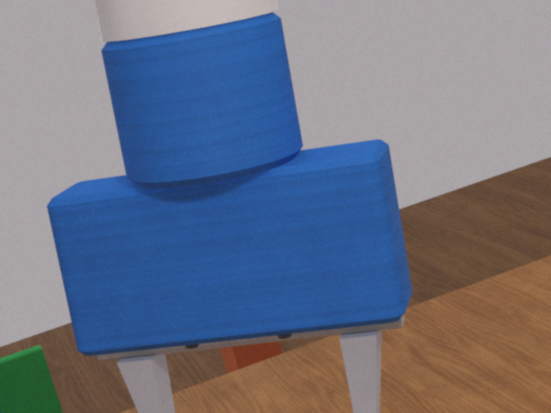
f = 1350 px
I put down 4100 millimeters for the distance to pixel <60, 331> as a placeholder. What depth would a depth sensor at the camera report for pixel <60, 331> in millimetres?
The camera is separated from pixel <60, 331> by 4632 millimeters.

